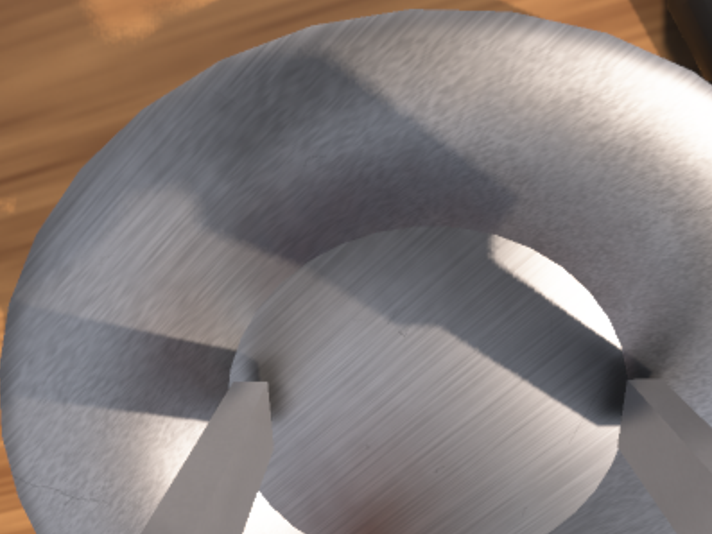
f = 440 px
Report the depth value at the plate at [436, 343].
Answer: about 87 mm
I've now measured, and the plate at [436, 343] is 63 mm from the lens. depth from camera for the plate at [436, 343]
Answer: 63 mm
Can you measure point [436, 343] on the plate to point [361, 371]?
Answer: about 12 mm
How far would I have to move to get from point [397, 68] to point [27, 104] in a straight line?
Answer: about 49 mm
